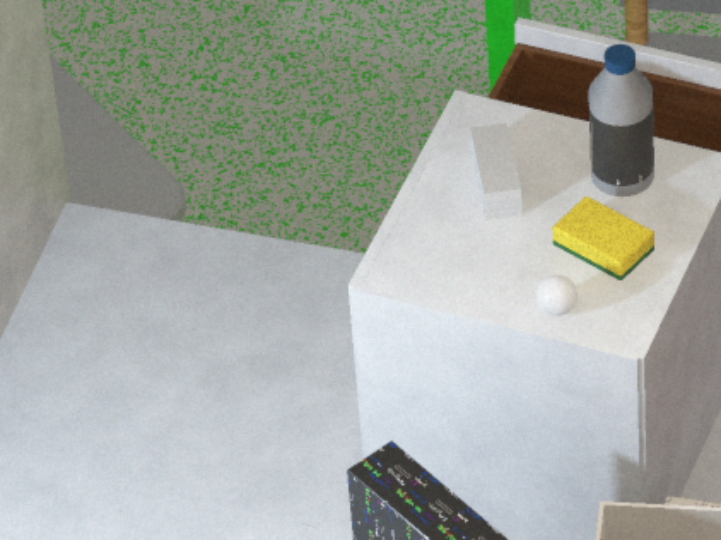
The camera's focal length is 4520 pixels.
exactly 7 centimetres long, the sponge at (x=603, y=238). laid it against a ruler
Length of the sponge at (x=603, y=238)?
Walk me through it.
Physical size ≈ 7.0 cm (as stated)
Answer: 7.0 cm
